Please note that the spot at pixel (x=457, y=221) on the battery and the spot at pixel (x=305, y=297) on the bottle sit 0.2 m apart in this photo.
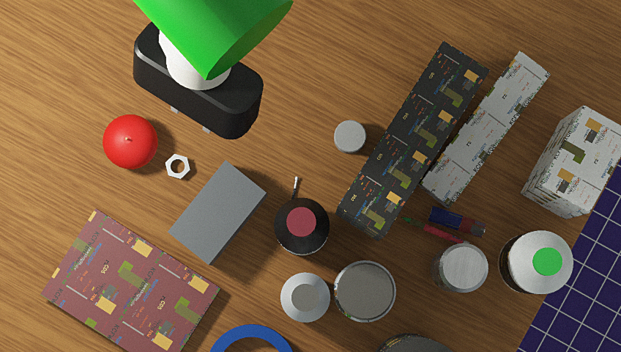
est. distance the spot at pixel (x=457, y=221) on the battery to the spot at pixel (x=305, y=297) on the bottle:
0.2 m
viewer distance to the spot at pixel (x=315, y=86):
1.6 m
